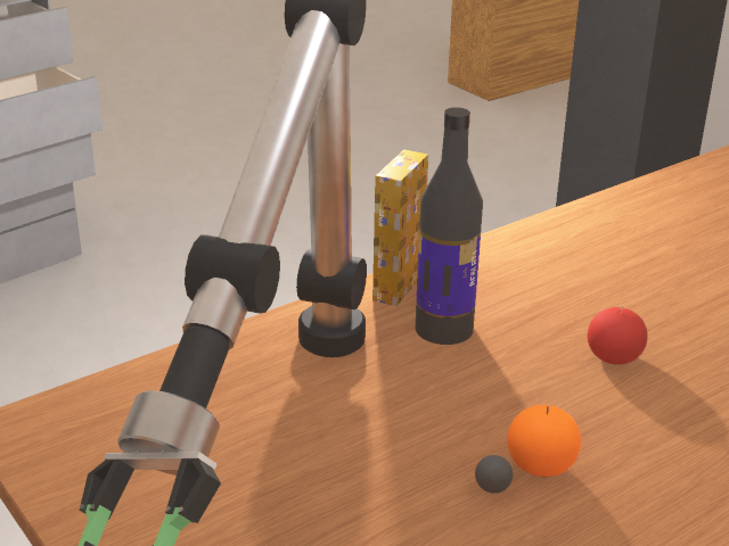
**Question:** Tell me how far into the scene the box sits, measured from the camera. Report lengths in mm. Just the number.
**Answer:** 1441

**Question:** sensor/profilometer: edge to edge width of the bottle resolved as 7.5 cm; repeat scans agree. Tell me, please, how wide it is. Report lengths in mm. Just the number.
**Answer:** 75

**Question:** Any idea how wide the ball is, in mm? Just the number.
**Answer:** 38

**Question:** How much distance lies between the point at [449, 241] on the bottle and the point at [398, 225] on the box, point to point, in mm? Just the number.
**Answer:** 112

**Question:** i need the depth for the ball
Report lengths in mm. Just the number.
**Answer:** 1163

